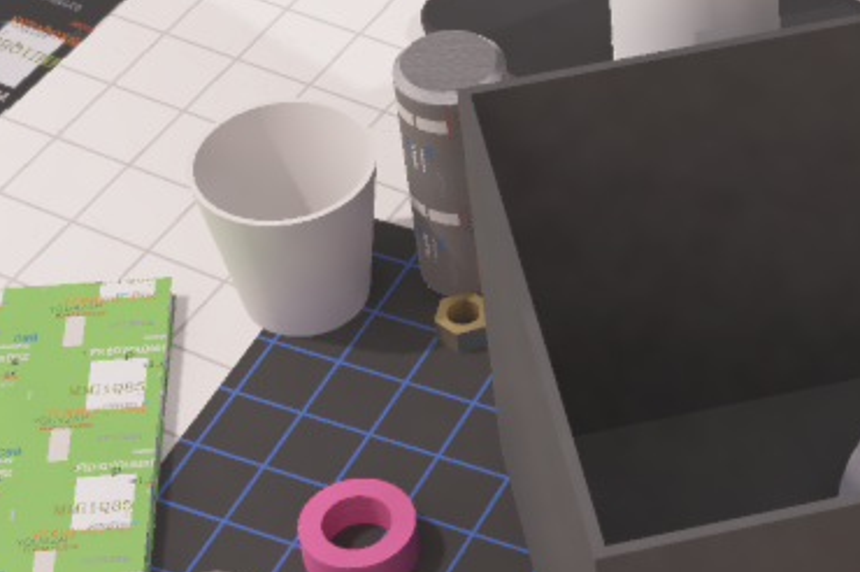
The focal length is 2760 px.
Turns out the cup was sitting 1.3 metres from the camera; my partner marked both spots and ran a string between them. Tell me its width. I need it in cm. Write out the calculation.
Distance ≈ 130.0 cm (given)
Edges: (205, 217), (373, 217)
Size in the image = 373 - 205 = 168 px
Real size = distance · size in the image / focal length = 130.0 · 168 / 2760 = 7.9 cm
